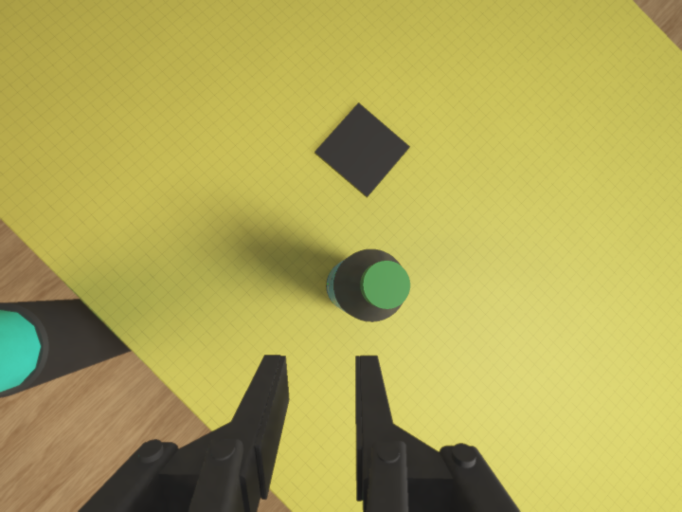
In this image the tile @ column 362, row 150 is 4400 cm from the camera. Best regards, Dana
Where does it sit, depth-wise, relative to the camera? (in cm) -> That 4400 cm doesn't fit this picture. I'd estimate 41.4 cm.
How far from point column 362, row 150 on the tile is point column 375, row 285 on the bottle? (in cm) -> 23.1 cm.
